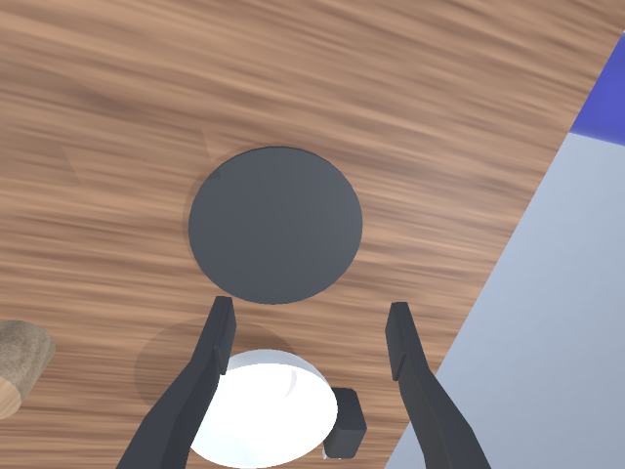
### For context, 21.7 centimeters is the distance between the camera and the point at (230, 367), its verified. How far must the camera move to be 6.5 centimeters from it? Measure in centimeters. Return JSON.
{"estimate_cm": 15.2}

